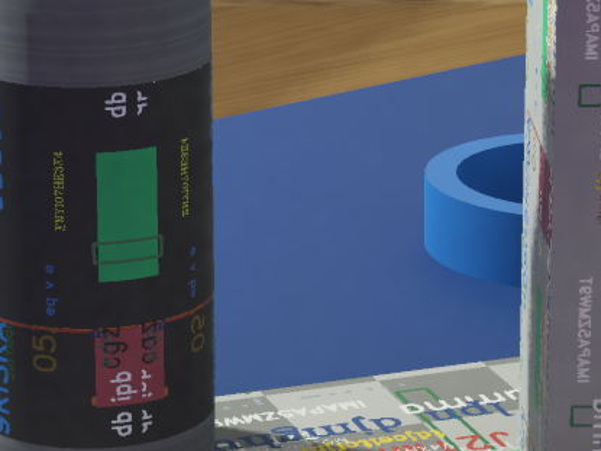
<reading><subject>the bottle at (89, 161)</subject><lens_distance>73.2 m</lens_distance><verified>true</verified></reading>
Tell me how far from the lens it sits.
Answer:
I think there's been a mix-up: it looks like 73.2 centimeters, not 73.2 m.
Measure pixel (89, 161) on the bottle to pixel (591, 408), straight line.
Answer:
My estimate is 13.9 centimeters.
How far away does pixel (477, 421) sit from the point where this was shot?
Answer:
It's 81.4 centimeters away.
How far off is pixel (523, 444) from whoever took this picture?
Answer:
Its depth is about 78.2 centimeters.
